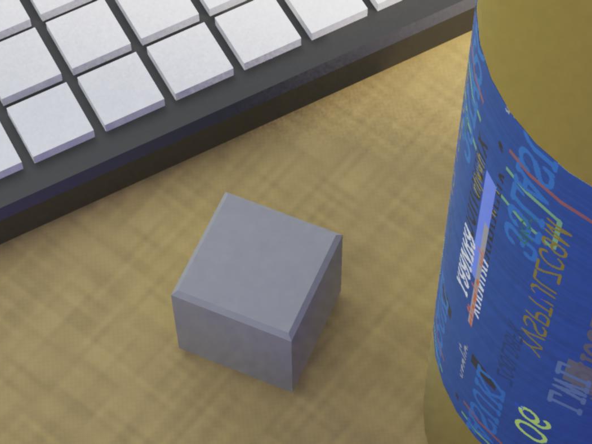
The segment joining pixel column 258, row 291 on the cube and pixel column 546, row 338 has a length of 99 mm.
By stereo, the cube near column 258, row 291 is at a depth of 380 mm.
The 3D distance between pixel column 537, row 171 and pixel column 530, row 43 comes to 26 mm.
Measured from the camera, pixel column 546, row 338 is 296 mm away.
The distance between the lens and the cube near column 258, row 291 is 380 mm.
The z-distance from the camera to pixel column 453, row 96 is 441 mm.
